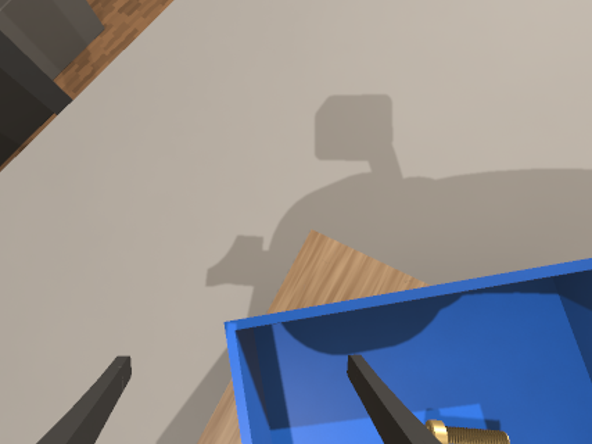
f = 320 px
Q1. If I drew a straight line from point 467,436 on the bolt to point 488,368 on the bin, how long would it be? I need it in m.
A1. 0.036 m

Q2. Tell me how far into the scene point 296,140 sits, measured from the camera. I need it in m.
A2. 0.222 m

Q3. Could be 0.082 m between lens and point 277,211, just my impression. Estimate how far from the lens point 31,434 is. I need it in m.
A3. 0.165 m

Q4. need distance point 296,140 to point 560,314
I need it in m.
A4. 0.172 m

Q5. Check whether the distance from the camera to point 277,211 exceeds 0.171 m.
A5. yep

